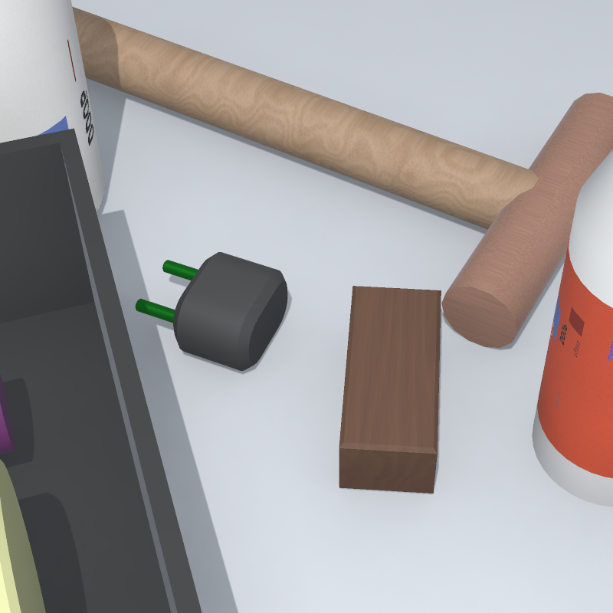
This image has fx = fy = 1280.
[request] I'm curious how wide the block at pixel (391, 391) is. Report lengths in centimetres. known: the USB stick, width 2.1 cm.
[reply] 2.8
